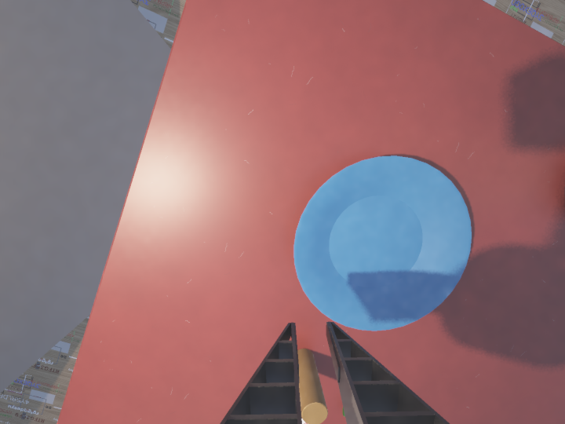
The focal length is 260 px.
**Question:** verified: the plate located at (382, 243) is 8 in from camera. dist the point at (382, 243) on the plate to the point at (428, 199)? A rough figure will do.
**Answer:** 2 in

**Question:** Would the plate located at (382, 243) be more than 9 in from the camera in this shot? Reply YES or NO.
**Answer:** NO

